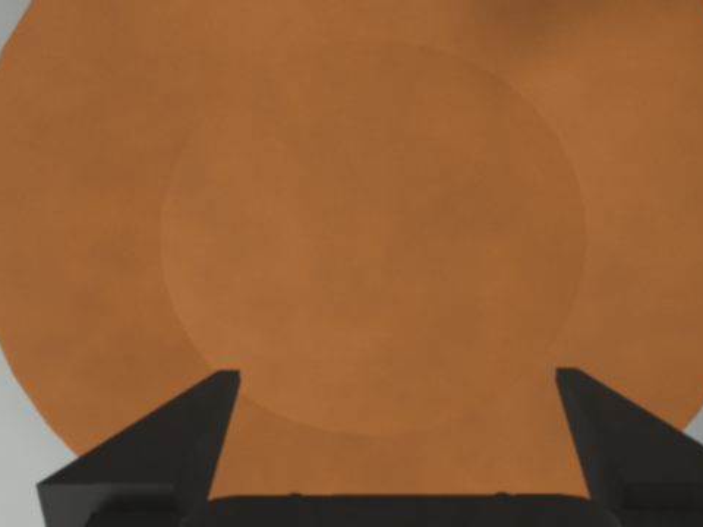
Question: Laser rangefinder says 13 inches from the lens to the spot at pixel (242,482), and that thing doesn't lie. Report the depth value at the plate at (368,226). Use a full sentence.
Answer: The range from the camera to the plate at (368,226) is 11.5 inches.

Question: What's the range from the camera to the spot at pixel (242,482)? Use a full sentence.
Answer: The z-distance from the camera to the spot at pixel (242,482) is 13 inches.

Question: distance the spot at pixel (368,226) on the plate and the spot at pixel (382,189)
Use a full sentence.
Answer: Between the spot at pixel (368,226) on the plate and the spot at pixel (382,189), the distance is 0.6 inches.

